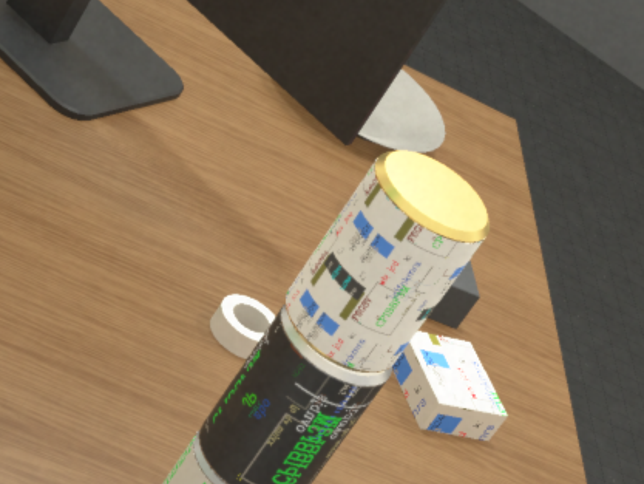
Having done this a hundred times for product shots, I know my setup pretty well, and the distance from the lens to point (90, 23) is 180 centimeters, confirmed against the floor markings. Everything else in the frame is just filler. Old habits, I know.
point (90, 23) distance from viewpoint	180 centimeters
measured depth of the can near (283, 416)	118.8 centimeters
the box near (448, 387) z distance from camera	160.6 centimeters
